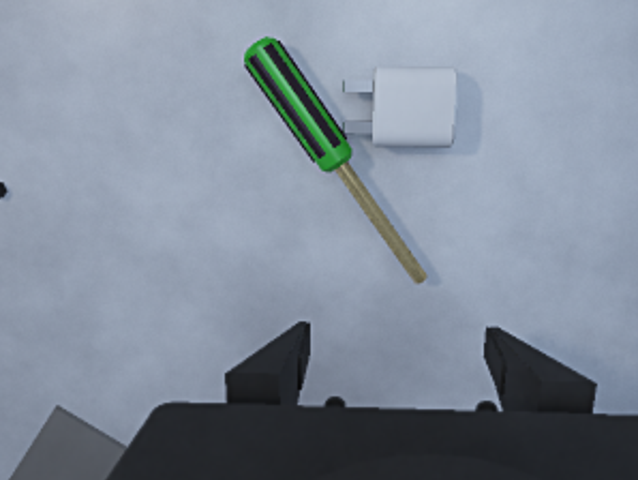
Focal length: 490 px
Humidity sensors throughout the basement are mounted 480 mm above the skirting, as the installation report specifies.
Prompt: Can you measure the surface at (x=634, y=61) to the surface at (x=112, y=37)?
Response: As the crow flies, the surface at (x=634, y=61) to the surface at (x=112, y=37) is 288 mm.

